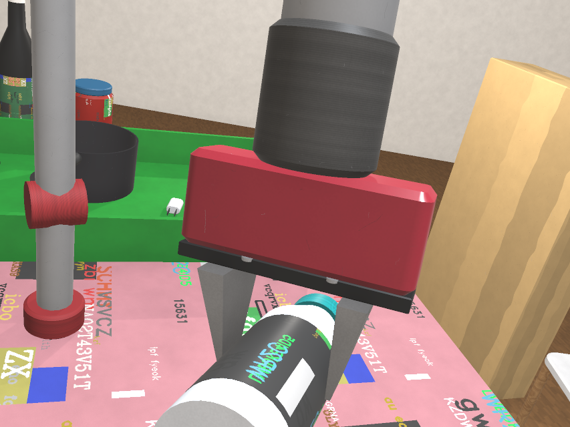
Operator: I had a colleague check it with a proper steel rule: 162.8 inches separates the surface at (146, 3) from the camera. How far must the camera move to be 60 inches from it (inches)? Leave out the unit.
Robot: 102.8
